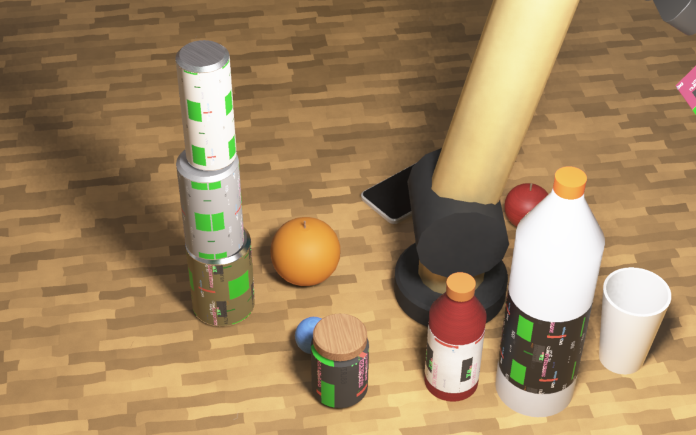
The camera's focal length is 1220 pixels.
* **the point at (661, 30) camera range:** 6.2 feet
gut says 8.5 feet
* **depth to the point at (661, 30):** 6.2 feet
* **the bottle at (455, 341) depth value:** 4.2 feet
